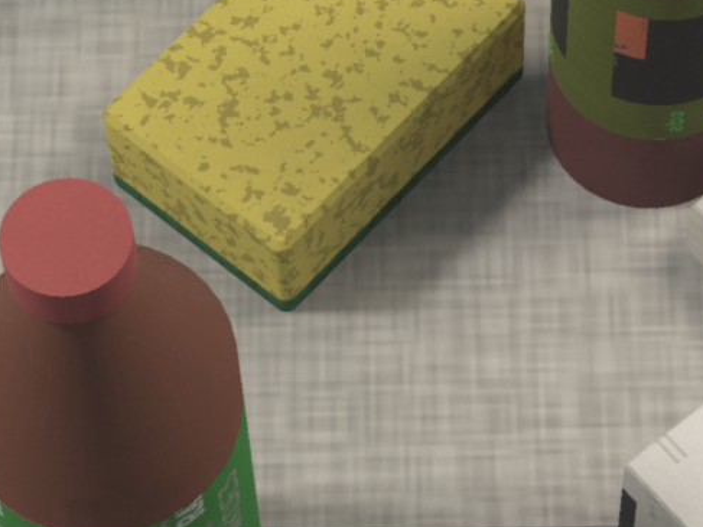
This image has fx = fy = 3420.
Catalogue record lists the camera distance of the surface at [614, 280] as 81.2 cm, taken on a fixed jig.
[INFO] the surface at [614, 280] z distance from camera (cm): 81.2
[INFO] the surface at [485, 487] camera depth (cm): 78.8
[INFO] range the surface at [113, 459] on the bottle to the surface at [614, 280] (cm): 19.7
